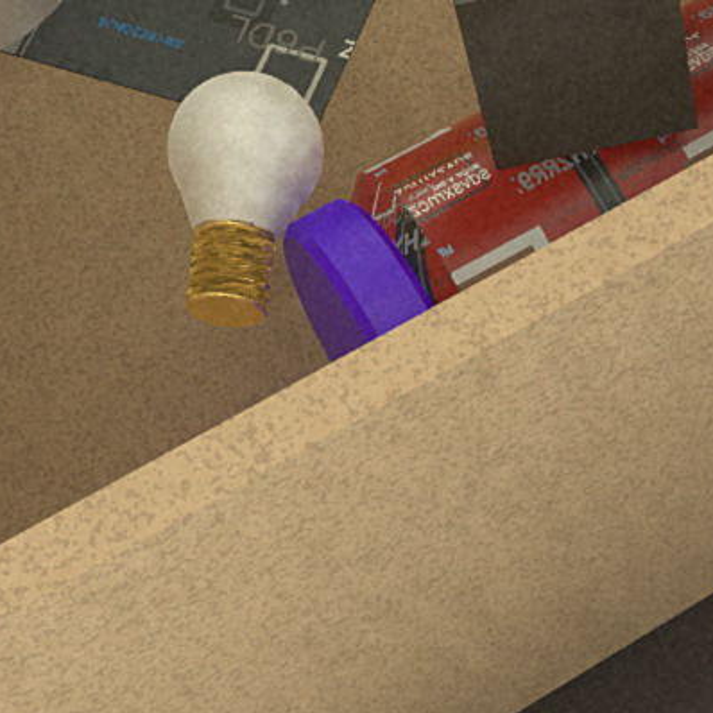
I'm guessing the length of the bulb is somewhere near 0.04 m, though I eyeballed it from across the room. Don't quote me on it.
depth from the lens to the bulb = 0.37 m
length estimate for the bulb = 0.05 m
